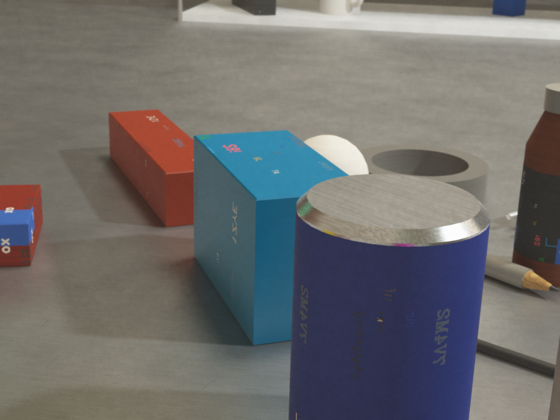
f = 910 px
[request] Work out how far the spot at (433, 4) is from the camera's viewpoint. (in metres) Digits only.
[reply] 2.003
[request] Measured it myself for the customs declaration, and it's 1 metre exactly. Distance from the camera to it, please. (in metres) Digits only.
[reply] 1
